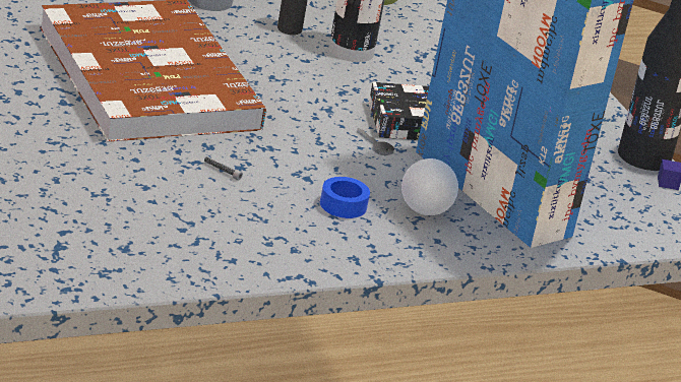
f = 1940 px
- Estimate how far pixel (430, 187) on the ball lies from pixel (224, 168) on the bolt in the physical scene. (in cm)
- Around 21 cm, point to point.
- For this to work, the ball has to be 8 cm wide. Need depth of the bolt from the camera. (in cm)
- Its depth is about 193 cm.
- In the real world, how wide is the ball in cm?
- The ball: about 6 cm.
